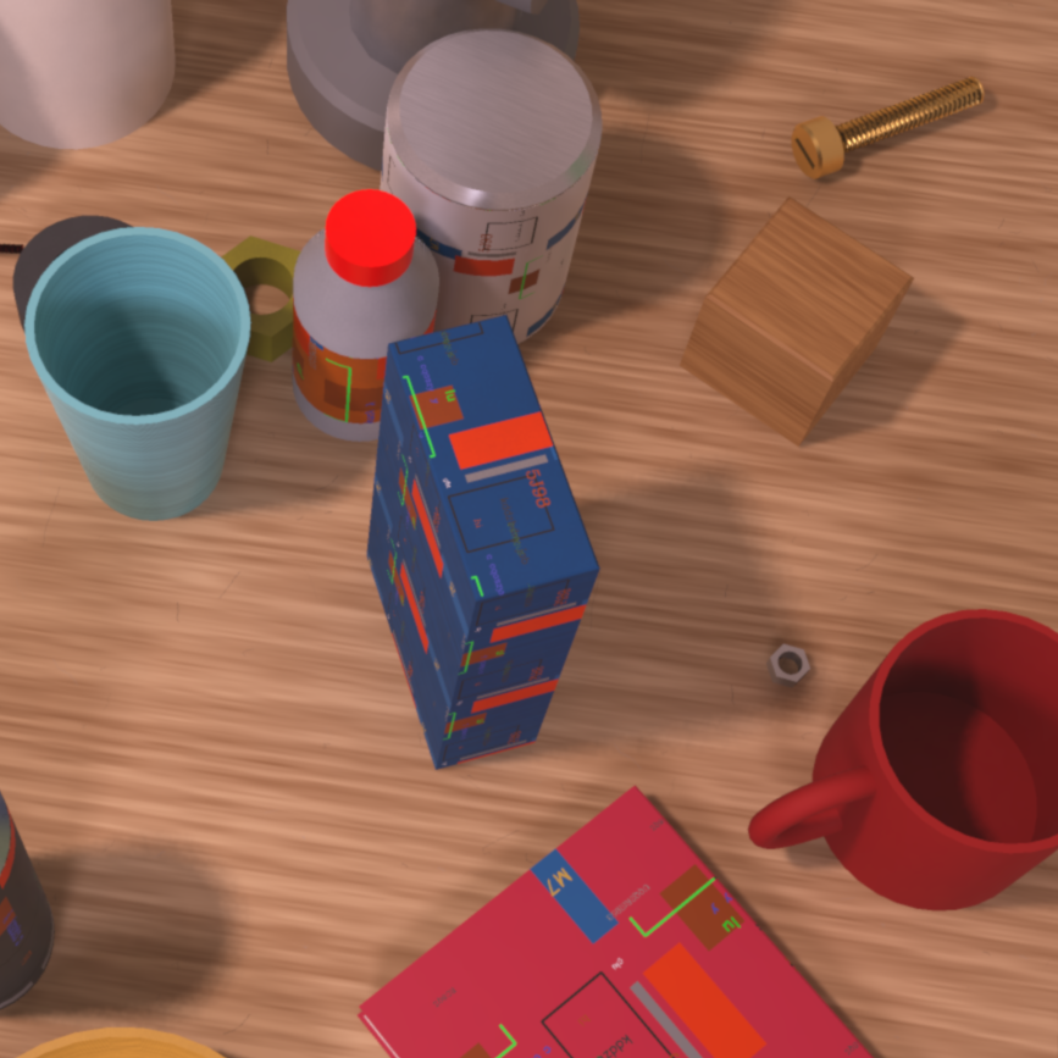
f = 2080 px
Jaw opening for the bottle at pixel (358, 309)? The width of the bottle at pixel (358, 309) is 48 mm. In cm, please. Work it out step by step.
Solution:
True size = 4.8 cm (as stated)
There's nothing to calculate: the width is 4.8 cm.
